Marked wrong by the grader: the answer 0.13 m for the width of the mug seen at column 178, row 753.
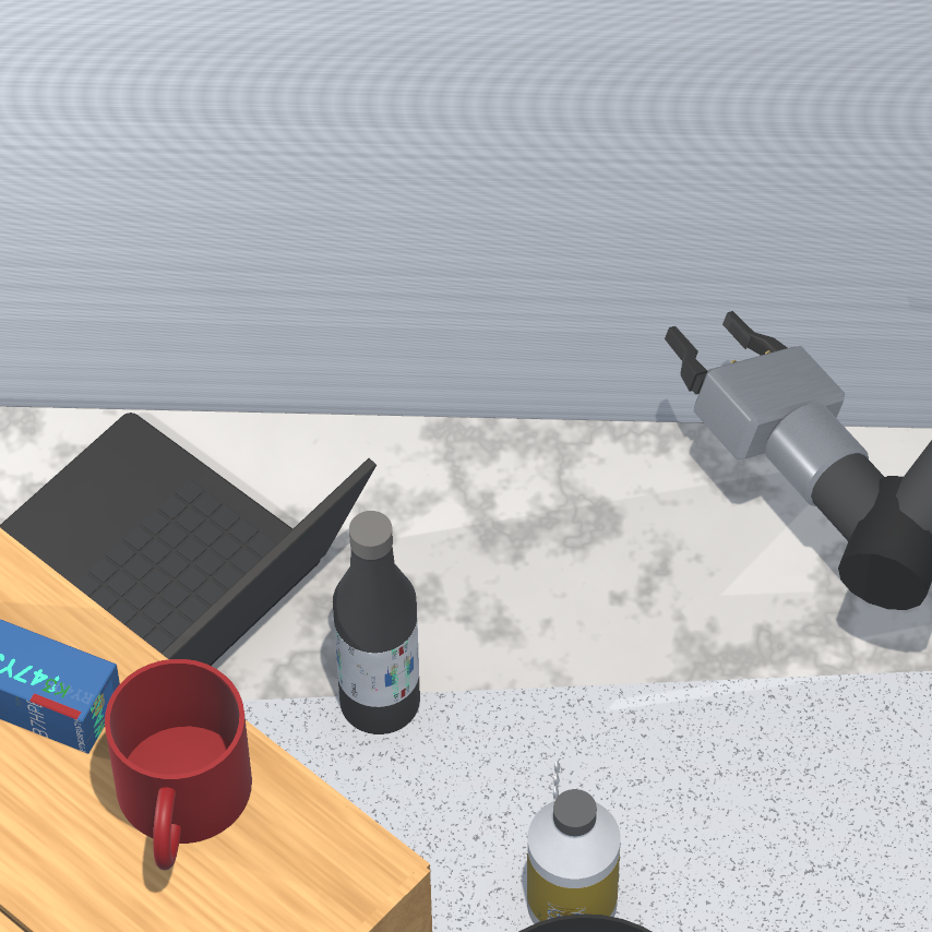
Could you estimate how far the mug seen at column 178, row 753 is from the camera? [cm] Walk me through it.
Physical span ≈ 7.8 cm
Opposite edges: (114, 774), (248, 750)
Apparent span = sqrt((248 - 114)^2 + (774 - 750)^2) = 136 px
Focal length ≈ 3710 px
Depth = focal length * physical span / apparent span = 3710 * 7.8 / 136 = 212.8 cm
